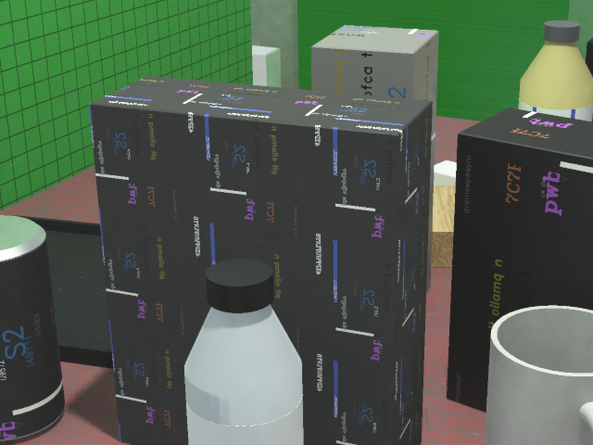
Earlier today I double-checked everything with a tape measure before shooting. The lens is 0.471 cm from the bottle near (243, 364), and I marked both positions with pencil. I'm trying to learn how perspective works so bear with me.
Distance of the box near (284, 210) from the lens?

The box near (284, 210) sits about 0.533 metres away.

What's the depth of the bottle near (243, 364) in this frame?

Roughly 0.471 metres. The 0.471 cm figure must have the wrong number or unit.

